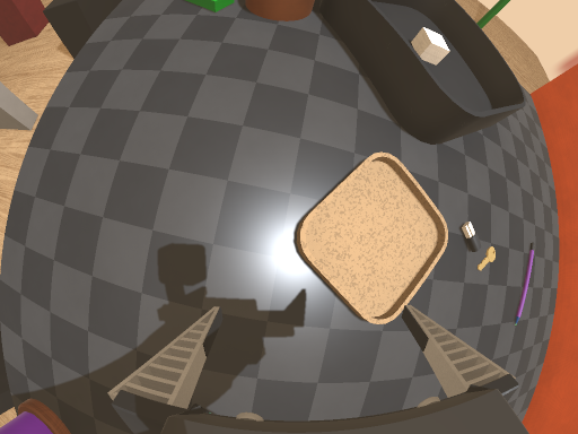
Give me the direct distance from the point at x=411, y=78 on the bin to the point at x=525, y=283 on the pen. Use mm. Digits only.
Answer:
345
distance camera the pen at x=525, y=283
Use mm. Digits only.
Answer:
244
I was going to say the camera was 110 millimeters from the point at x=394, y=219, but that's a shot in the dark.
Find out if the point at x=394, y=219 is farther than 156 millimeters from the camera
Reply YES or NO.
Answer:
YES
